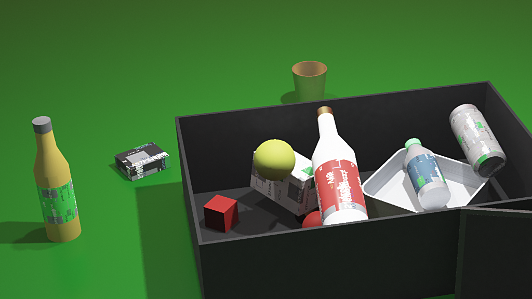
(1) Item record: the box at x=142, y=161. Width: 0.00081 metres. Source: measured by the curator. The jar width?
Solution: It's about 0.06 metres across.
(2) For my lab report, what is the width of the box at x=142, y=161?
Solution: I think there's been a mix-up: it looks like 0.1 metres, not 0.00081 metres.
